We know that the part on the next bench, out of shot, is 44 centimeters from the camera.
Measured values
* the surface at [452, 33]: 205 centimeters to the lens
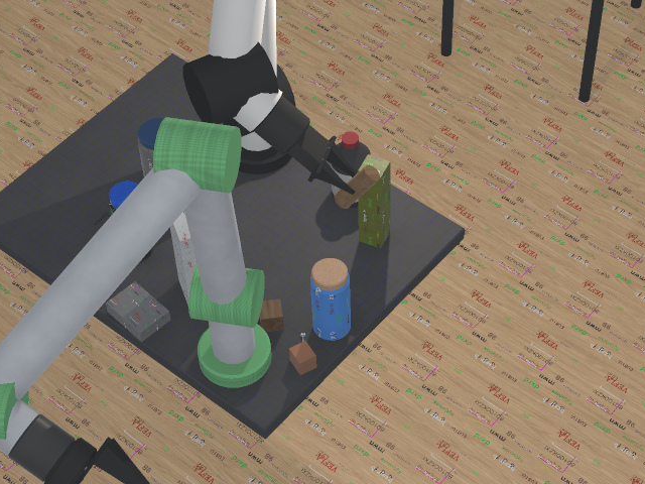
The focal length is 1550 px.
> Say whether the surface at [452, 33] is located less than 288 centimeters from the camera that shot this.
yes
